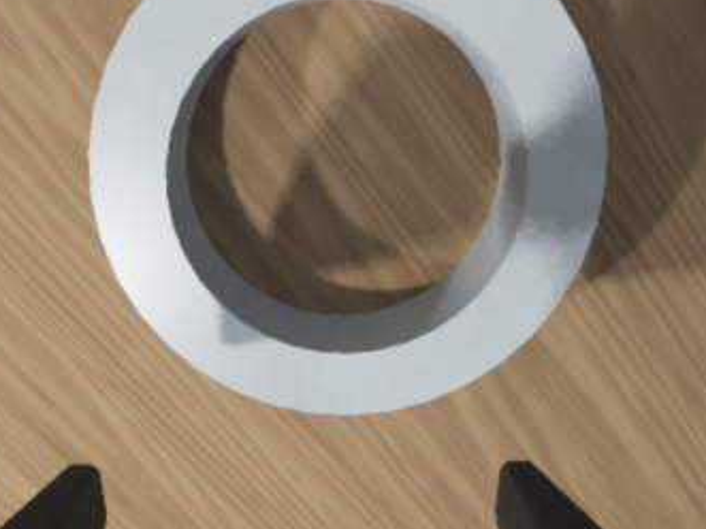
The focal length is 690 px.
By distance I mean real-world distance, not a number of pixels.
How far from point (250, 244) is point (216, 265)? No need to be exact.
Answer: Straight line: 1 cm.
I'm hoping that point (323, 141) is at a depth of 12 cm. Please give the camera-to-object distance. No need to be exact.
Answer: 17 cm, roughly.
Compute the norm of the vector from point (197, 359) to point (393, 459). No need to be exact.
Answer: Approximately 7 cm.
